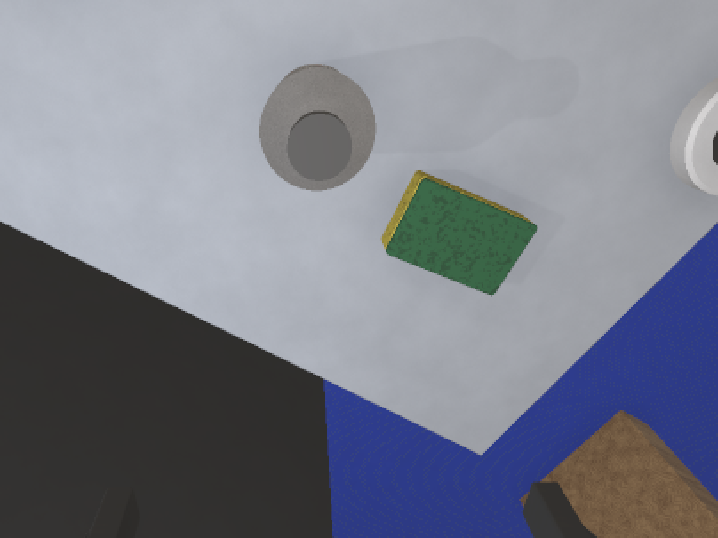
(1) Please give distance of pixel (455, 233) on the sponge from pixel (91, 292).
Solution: About 73.7 centimeters, straight-line.
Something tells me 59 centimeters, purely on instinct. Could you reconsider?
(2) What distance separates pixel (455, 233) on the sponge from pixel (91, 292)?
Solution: About 73.7 centimeters.
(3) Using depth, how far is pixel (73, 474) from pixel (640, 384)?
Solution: Roughly 145.5 centimeters in a straight line.
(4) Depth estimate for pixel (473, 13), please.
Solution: It's about 36.4 centimeters away.
